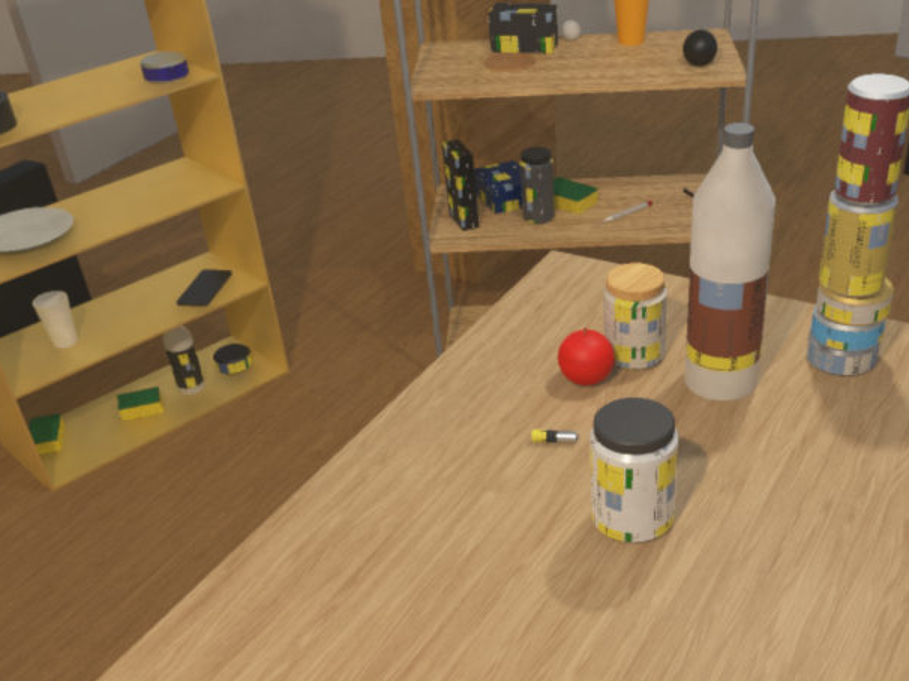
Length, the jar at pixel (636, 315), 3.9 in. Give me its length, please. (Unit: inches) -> 3.9 in
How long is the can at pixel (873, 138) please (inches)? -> 4 in
